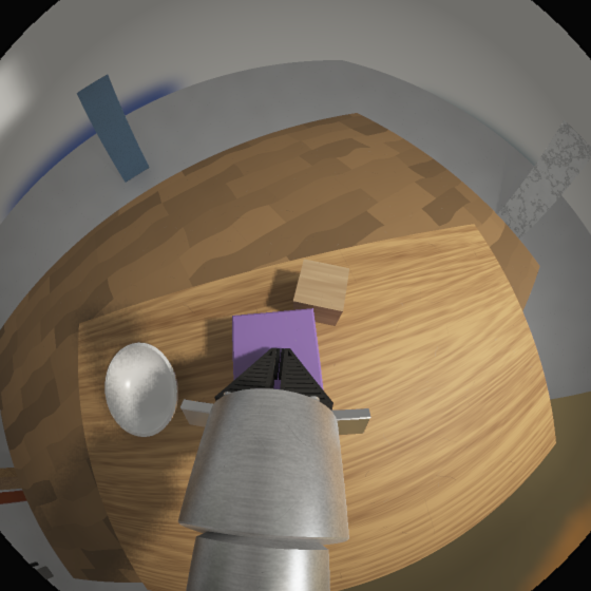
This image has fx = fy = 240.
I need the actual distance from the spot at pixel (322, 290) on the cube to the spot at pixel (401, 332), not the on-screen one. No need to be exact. About 10 centimeters.
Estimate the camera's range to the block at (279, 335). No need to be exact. About 16 centimeters.
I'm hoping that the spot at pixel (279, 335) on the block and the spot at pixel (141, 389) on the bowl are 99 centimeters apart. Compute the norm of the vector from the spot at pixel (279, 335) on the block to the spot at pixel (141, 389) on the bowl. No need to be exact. About 16 centimeters.
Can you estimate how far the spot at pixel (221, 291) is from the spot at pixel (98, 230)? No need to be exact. About 28 centimeters.
